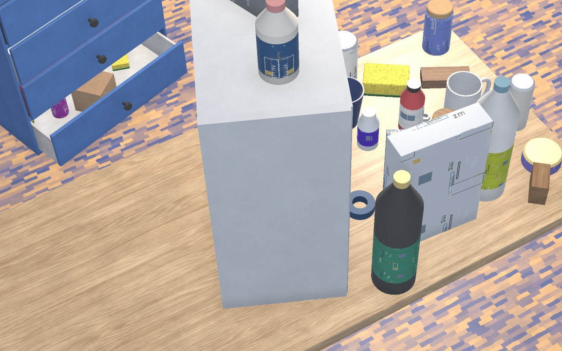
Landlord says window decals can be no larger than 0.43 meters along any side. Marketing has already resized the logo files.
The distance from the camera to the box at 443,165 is 2 meters.
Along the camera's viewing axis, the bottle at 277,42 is 1.64 meters out.
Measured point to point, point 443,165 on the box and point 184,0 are 1.94 meters apart.
